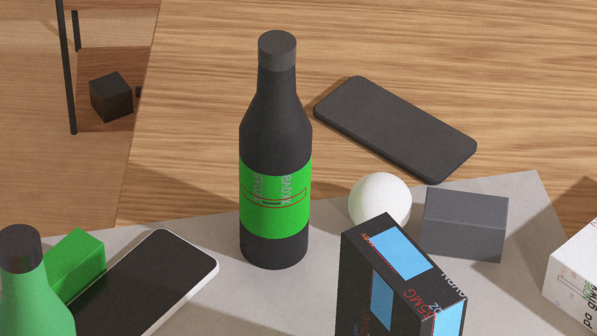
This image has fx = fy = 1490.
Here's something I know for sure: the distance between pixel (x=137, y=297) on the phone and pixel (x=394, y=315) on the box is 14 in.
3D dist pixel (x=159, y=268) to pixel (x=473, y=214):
13.5 in.
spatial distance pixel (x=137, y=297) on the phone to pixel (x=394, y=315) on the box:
14 in.
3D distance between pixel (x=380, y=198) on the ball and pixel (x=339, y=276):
9 in.
